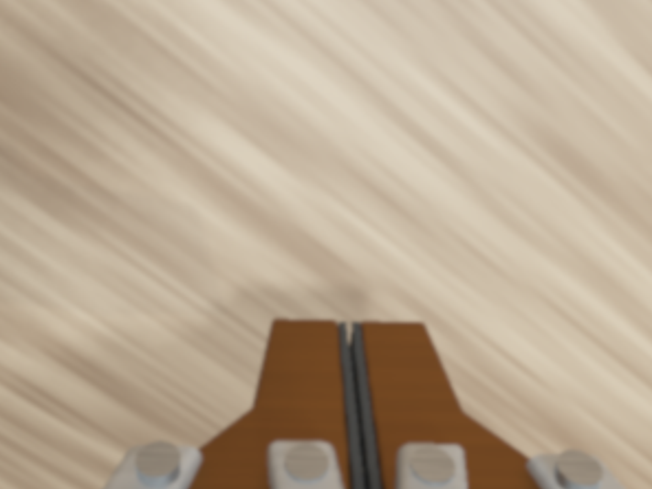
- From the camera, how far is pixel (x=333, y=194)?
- 12 centimeters.
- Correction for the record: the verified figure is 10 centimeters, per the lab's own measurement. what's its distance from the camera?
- 10 centimeters.
